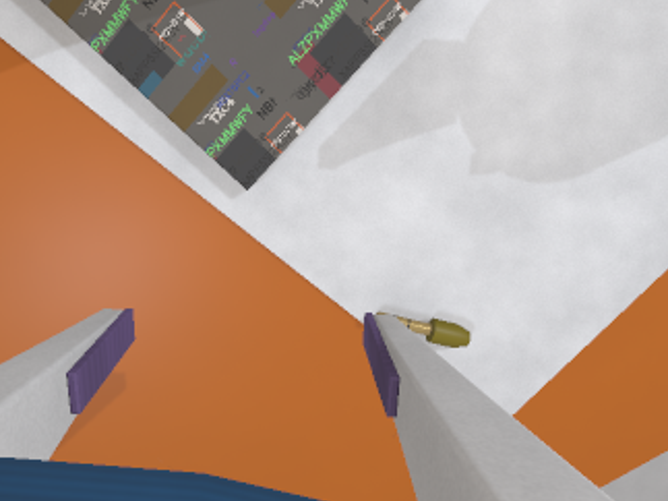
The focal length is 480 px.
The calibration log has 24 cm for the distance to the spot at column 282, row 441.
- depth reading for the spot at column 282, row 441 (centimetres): 24
